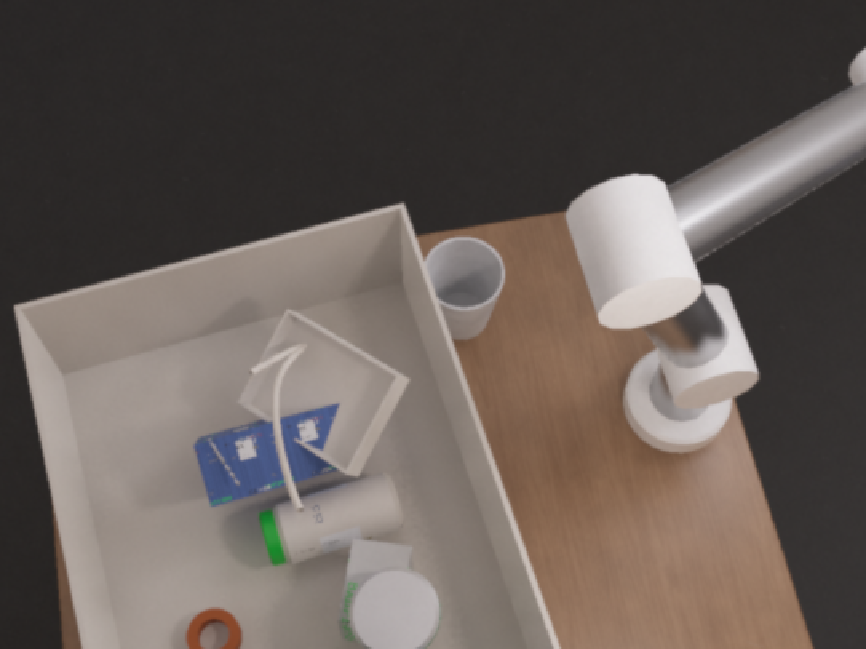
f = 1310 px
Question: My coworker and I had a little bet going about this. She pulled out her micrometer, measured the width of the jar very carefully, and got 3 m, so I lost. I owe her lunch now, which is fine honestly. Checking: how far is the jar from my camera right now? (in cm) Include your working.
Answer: 3 m can't be right, so I'll go by the picture.
Physical size: about 6.0 cm
Edges: (323, 492), (340, 548)
Size in the image = sqrt((340 - 323)^2 + (548 - 492)^2) = 59 px
Distance = focal length * physical size / size in the image = 1310 * 6.0 / 59 = 133.2 cm
